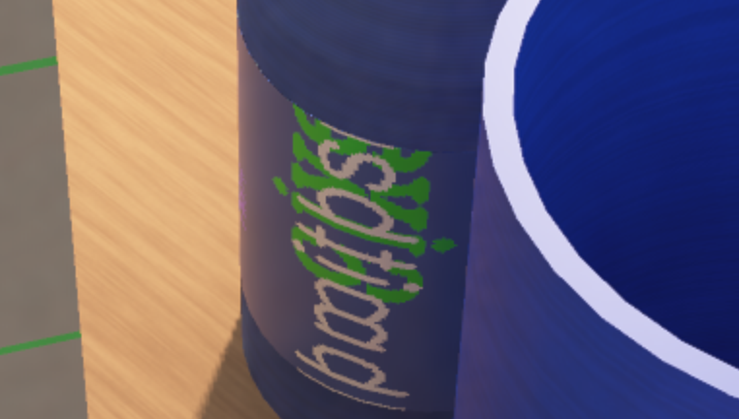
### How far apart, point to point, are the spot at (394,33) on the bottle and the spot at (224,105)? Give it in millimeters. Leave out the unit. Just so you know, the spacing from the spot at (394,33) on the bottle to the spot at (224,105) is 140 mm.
140

